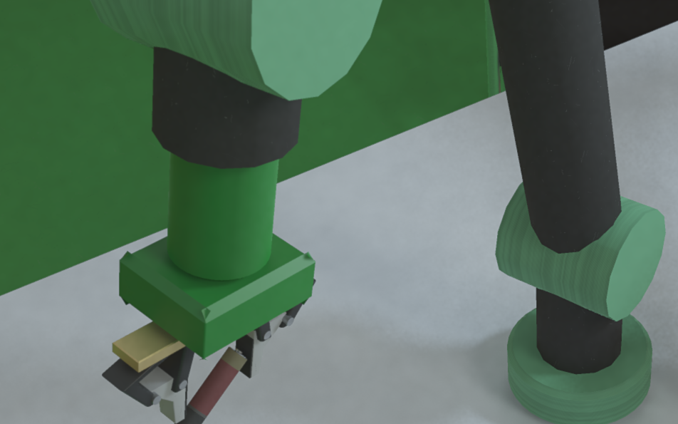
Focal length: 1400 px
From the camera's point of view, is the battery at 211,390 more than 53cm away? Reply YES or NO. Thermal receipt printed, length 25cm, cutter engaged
YES.
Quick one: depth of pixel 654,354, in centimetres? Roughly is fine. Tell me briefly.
It's roughly 102cm from the lens.
